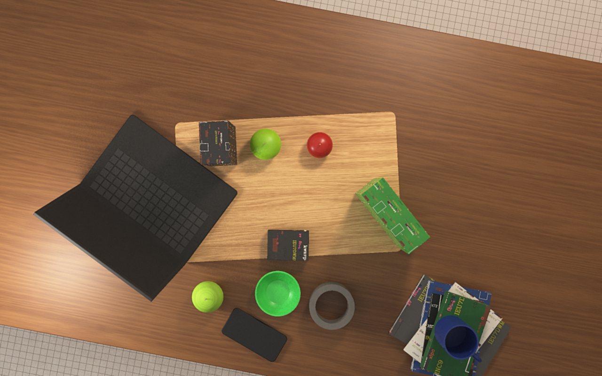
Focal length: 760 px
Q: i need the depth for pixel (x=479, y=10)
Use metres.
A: 2.49 m
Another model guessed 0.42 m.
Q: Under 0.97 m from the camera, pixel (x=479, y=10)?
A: No
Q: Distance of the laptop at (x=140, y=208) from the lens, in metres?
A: 1.78 m
